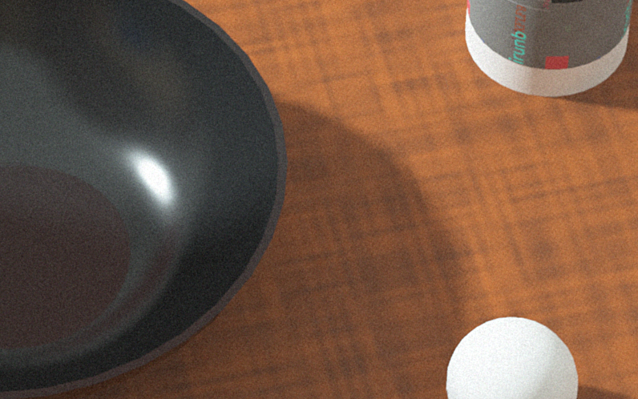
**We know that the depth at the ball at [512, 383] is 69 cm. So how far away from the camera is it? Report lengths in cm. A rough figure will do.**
It's 69 cm.

